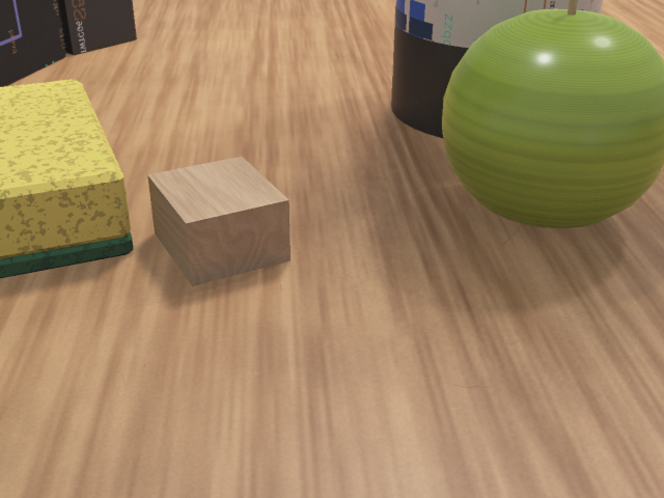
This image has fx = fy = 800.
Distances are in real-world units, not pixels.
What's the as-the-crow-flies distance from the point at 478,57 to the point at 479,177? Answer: around 3.7 centimeters
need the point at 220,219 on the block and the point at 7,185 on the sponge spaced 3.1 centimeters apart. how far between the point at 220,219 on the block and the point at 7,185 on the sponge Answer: around 6.2 centimeters
